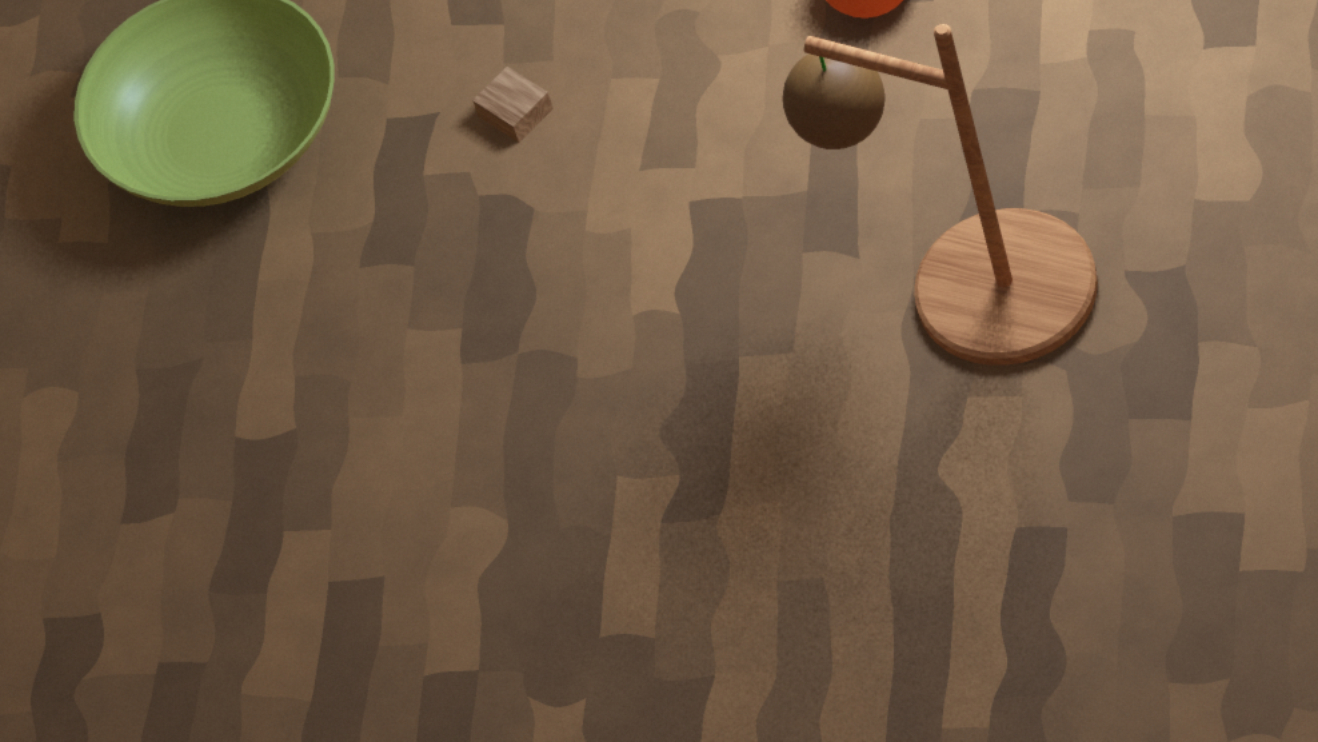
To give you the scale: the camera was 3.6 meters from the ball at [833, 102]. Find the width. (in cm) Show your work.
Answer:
Distance from the camera ≈ 360.0 cm (from the question)
Edges: (783, 93), (880, 117)
Apparent size = √((880 − 783)² + (117 − 93)²) = 100 px
Focal length ≈ 6420 px
Physical size = distance from the camera × apparent size ÷ focal length = 360.0 × 100 ÷ 6420 = 5.6 cm
